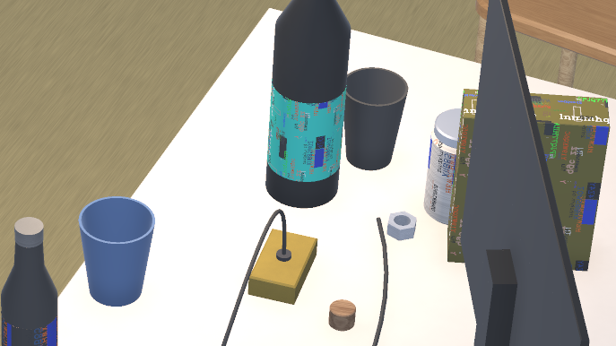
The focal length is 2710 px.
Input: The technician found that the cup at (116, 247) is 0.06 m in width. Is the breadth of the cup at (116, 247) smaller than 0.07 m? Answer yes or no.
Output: yes
